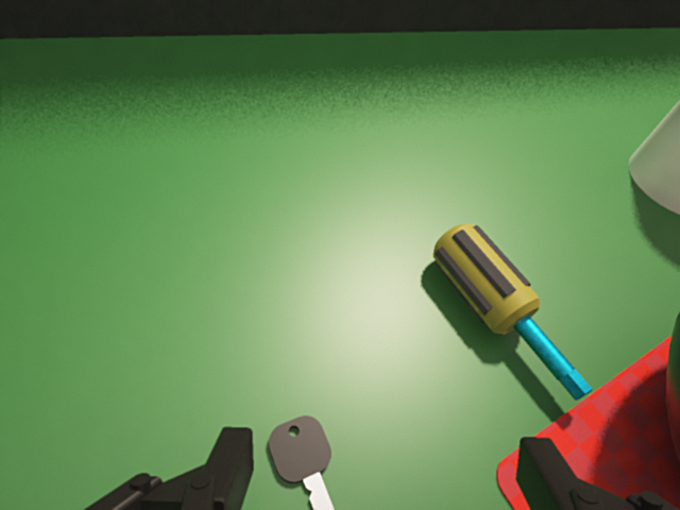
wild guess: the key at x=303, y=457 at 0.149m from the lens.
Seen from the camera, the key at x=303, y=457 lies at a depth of 0.166m.
